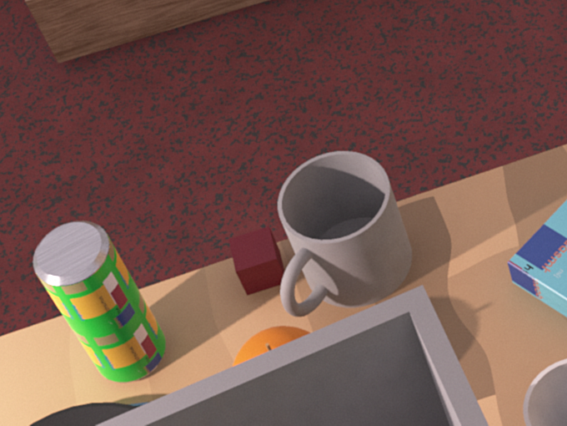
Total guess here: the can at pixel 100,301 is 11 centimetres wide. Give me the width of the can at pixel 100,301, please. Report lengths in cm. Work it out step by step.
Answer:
Depth ≈ 114.4 cm
Endpoints: (68, 323), (133, 280)
Span in the image = √((133 − 68)² + (323 − 280)²) = 78 px
Focal length ≈ 1660 px
Actual span = depth × span in the image / focal length = 114.4 × 78 / 1660 = 5.4 cm
